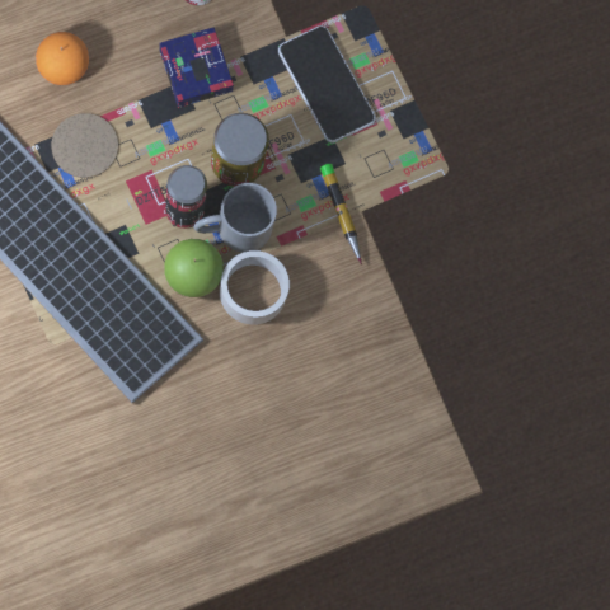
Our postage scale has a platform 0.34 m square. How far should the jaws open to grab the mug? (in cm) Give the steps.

Distance from the camera: about 282.9 cm
Opposite edges: (224, 239), (270, 194)
Size in pixels = sqrt((270 - 224)^2 + (239 - 194)^2) = 64 px
Focal length: about 2090 px
True size = distance from the camera * size in pixels / focal length = 282.9 * 64 / 2090 = 8.7 cm
